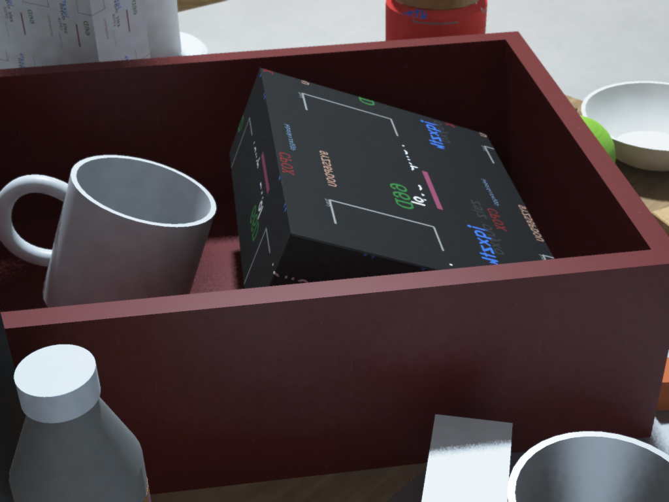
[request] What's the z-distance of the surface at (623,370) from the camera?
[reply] ~21.8 in
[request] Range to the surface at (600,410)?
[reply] ~22.4 in
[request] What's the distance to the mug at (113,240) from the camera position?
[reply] ~22.1 in
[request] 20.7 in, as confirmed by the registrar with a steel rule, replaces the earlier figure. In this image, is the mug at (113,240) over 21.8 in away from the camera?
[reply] No
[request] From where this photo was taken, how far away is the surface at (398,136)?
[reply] ~25.3 in
